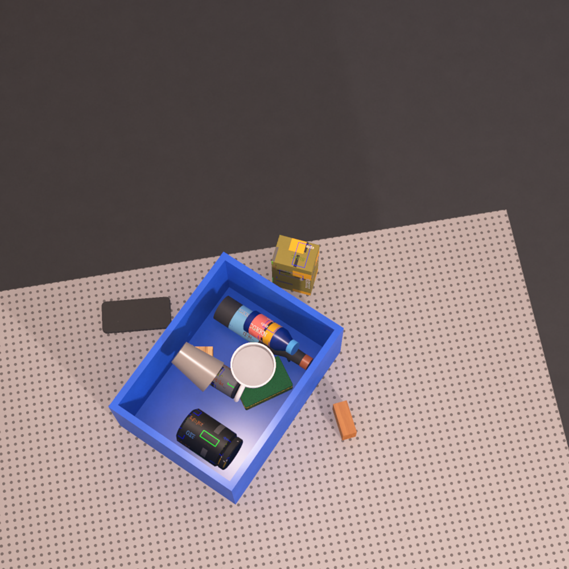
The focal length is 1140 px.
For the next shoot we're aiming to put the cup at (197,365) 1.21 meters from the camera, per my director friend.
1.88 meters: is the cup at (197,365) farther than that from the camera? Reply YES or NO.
YES
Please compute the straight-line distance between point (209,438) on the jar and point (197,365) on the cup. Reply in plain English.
0.16 meters or so.
